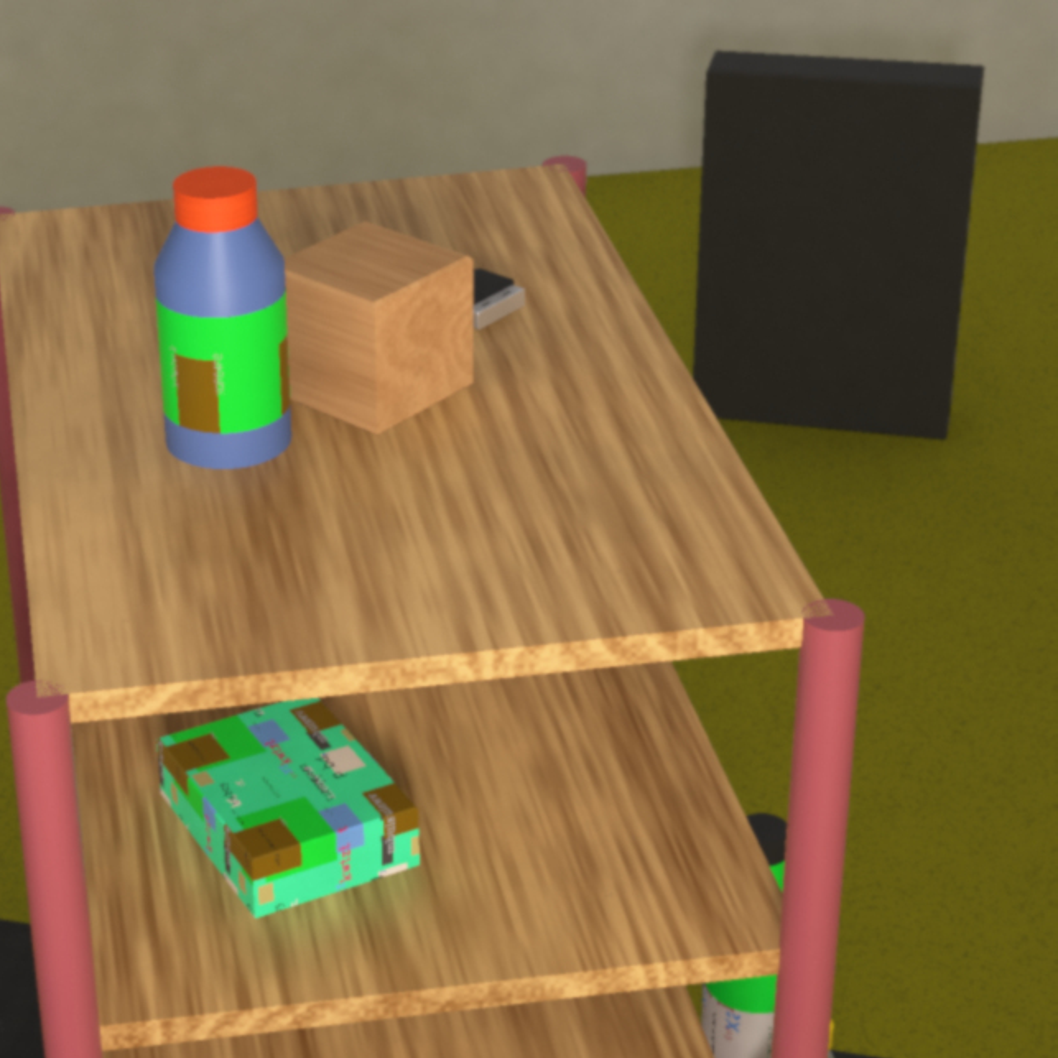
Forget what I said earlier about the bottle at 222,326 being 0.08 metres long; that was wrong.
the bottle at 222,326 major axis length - 0.11 metres.
